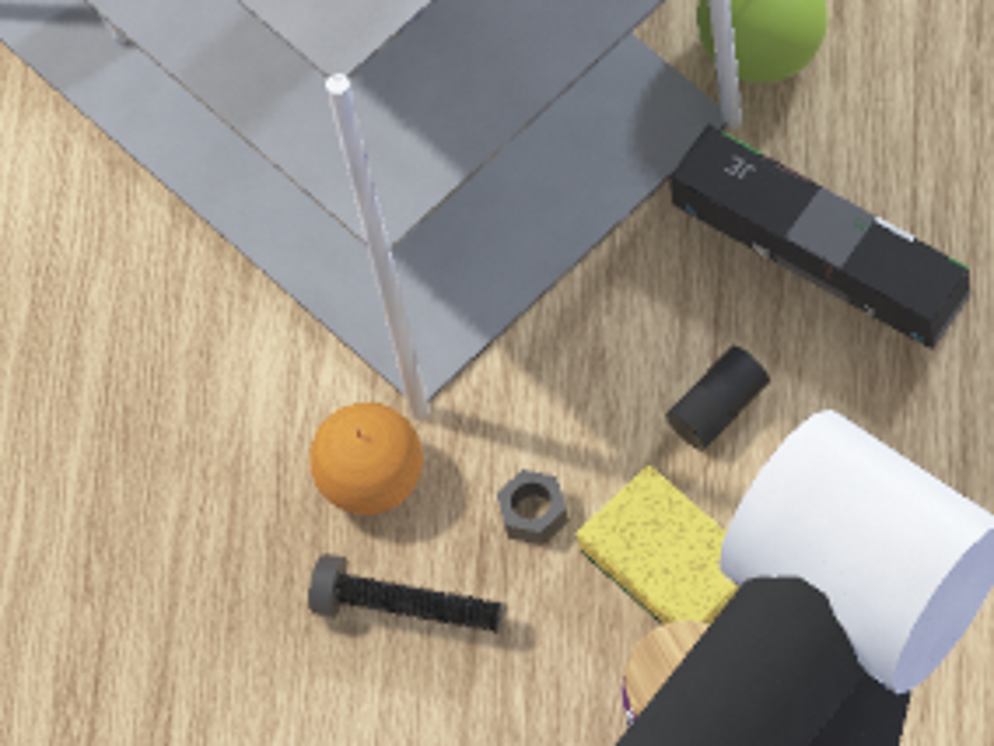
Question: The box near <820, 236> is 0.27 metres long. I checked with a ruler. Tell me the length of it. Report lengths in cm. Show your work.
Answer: Actual size = 27.0 cm (your figure)
No estimate is needed, so the answer is 27.0 cm.
